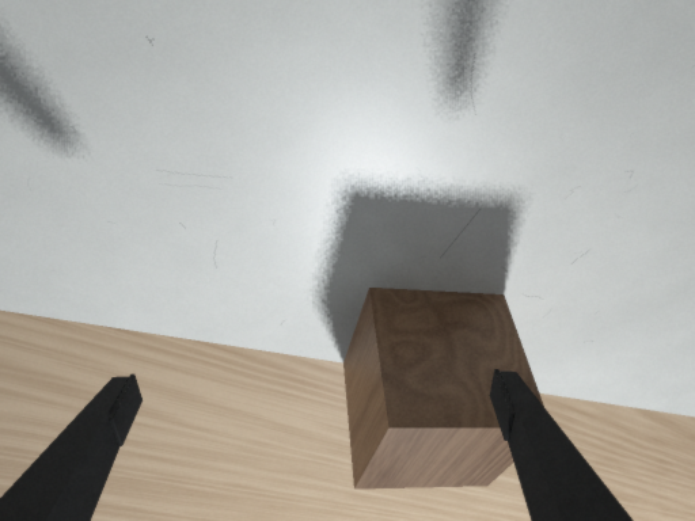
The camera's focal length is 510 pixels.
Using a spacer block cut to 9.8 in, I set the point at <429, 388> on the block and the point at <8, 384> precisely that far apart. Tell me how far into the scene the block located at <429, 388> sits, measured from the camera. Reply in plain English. It's 8.9 in away.
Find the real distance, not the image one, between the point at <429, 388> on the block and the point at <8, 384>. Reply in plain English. Straight line: 9.8 in.
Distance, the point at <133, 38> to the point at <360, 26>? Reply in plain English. I get 2.8 in.
